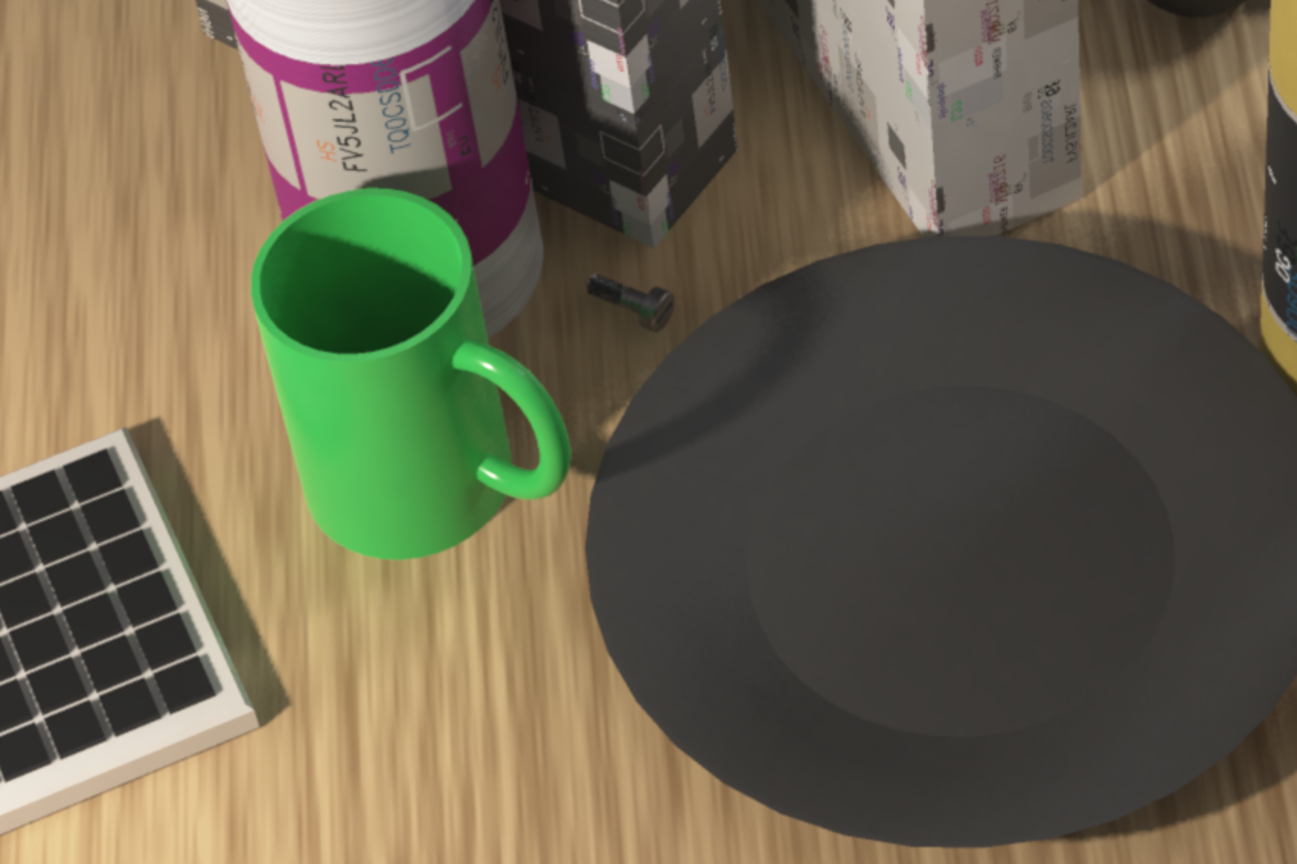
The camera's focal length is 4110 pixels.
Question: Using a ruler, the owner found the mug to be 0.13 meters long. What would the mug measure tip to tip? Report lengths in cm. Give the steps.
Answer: Physical span = 13.0 cm (given)
Answer: 13.0 cm
